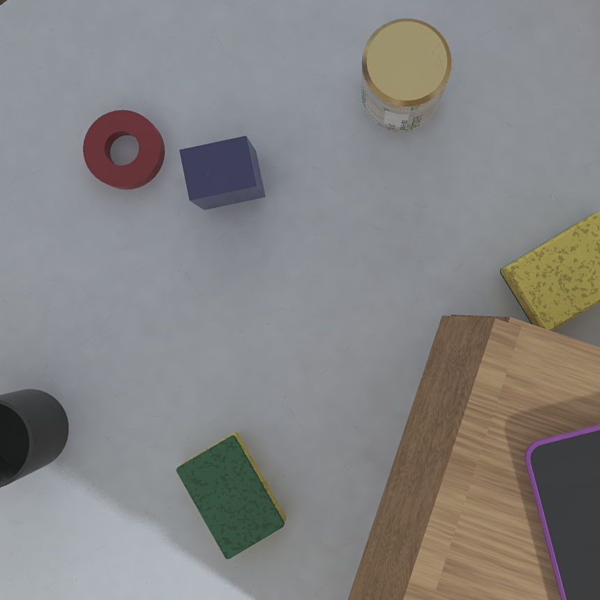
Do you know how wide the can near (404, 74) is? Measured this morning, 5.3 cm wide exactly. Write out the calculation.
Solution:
Physical span ~ 5.3 cm (as stated)
There's nothing to calculate: the width is 5.3 cm.
